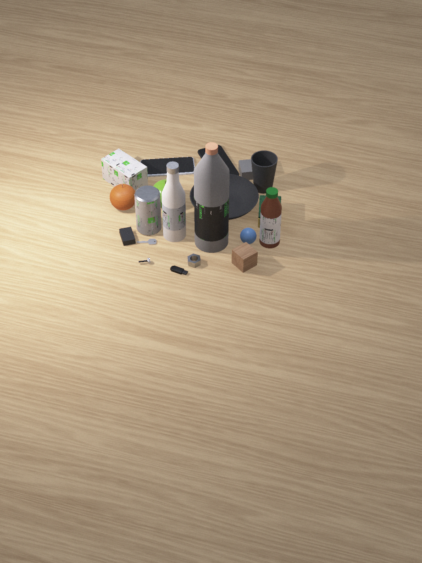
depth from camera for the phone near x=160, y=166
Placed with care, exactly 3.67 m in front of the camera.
3.67 m

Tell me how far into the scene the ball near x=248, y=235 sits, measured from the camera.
3.38 m

